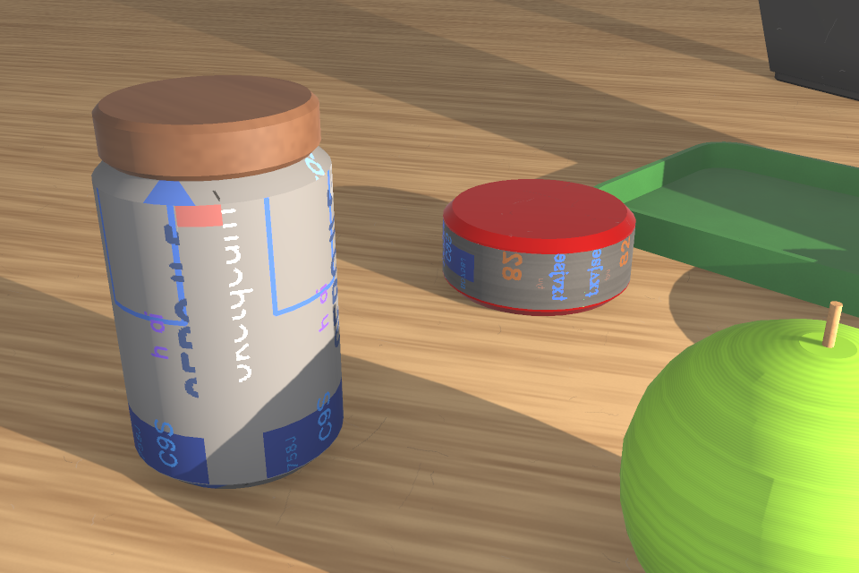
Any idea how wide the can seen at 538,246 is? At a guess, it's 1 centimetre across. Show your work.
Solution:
Depth ≈ 39.8 cm
Edges: (443, 245), (633, 249)
Size in pixels = √((633 − 443)² + (249 − 245)²) = 190 px
Focal length ≈ 920 px
True size = depth × size in pixels ÷ focal length = 39.8 × 190 ÷ 920 = 8.2 cm
